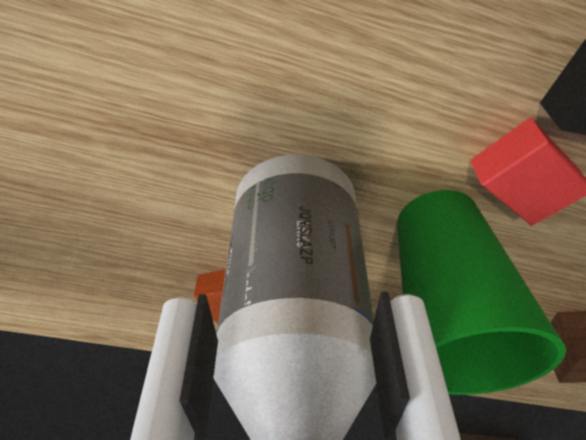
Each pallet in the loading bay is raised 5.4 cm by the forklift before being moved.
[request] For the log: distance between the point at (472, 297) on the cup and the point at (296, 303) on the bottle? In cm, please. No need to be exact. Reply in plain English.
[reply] 8 cm or so.
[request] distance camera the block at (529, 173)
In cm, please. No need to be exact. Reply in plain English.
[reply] Depth: 20 cm.
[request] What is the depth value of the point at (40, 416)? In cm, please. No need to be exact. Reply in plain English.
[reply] I'd say 216 cm.
